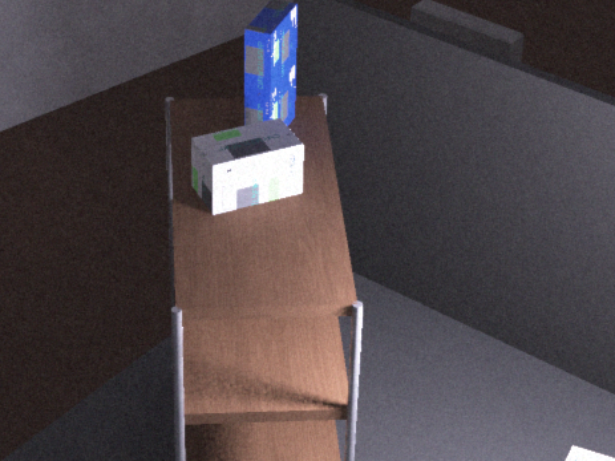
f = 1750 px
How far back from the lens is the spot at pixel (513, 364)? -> 2.74m.
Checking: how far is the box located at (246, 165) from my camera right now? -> 2.15m.
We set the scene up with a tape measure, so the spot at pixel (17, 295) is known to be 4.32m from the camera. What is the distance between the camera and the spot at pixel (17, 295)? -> 4.32m.
